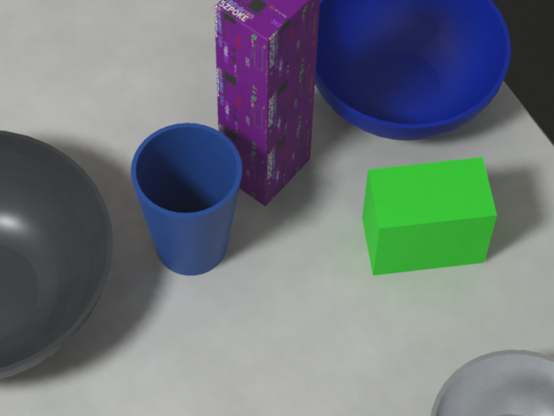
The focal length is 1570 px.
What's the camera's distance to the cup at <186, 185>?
1.015 metres

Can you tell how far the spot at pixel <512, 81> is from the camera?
2.128 metres

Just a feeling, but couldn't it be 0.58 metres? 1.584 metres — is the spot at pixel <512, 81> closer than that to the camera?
No

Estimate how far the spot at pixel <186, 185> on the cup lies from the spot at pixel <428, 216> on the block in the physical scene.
0.16 metres

